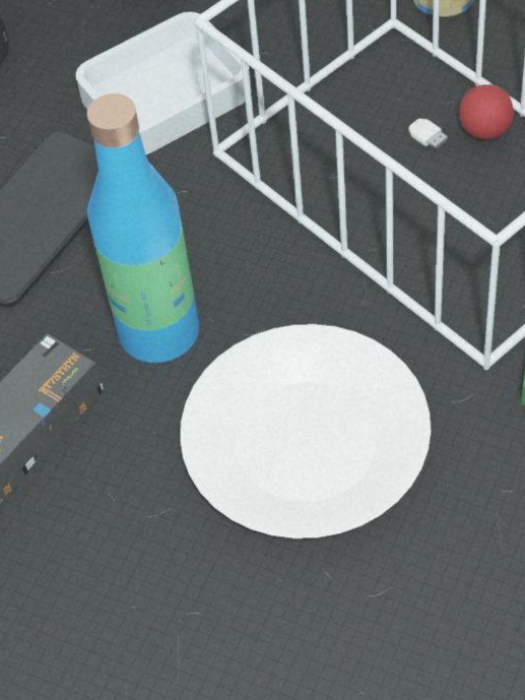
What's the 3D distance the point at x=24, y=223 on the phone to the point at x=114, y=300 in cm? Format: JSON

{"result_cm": 15.6}

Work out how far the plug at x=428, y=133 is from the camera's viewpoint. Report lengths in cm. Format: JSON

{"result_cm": 124.4}

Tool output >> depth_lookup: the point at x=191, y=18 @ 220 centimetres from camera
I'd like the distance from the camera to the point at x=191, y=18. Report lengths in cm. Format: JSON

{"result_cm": 220}

